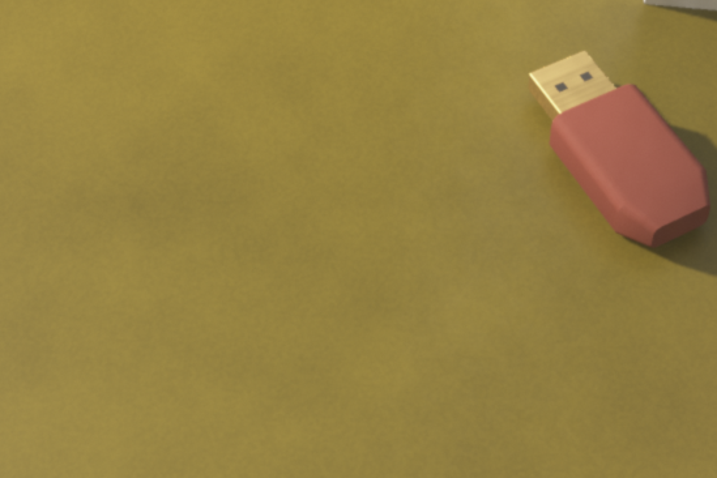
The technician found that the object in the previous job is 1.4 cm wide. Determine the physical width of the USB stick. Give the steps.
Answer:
Distance from the camera ≈ 24.2 cm
Endpoints: (576, 179), (660, 116)
Span in the image = √((660 − 576)² + (179 − 116)²) = 105 px
Focal length ≈ 1410 px
Physical span = distance from the camera × span in the image / focal length = 24.2 × 105 / 1410 = 1.8 cm
